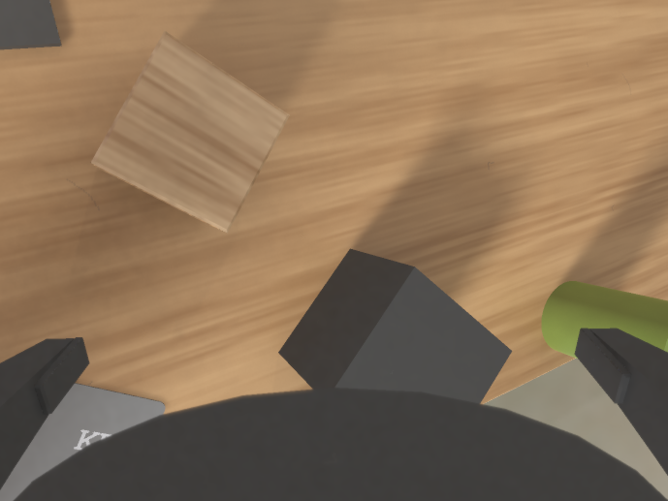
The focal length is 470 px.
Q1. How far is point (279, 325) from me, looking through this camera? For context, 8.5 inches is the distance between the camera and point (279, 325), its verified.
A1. 8.5 inches

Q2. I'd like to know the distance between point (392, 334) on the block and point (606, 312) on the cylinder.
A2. About 5.8 inches

